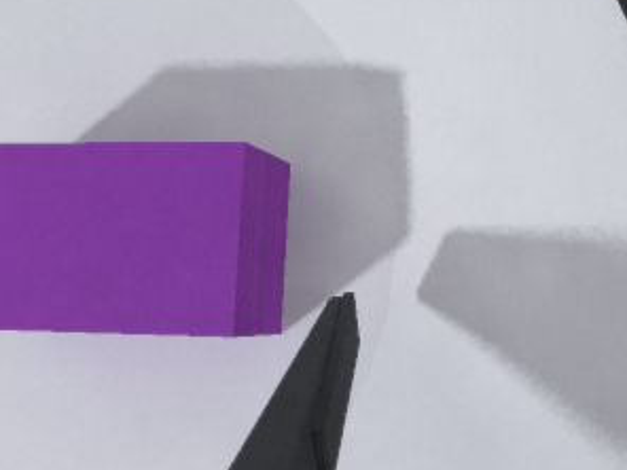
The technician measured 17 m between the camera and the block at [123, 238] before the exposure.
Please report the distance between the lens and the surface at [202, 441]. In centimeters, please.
18.3cm
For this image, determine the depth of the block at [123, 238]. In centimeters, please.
Roughly 16.6cm. The 17 m figure must have the wrong number or unit.
